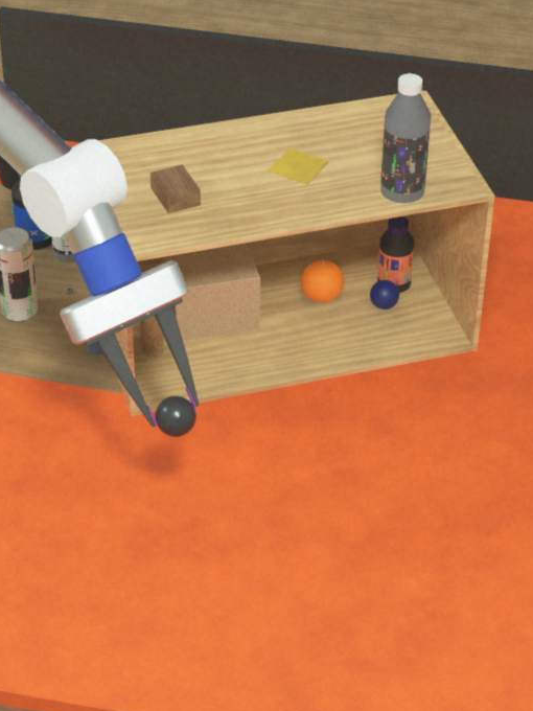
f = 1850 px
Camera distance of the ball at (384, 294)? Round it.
The camera is 9 ft from the ball at (384, 294).
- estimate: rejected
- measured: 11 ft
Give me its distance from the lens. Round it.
Depth: 11 ft.
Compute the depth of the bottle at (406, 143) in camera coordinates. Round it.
10 ft.
